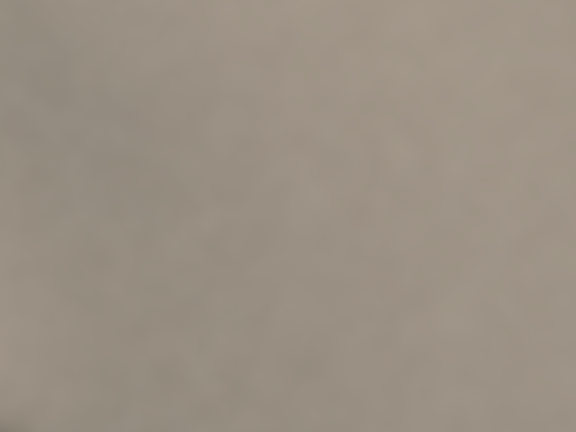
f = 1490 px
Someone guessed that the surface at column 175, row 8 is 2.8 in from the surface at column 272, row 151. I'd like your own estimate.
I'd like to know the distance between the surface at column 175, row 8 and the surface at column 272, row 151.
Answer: 2.5 in
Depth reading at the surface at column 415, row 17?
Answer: 20.1 in
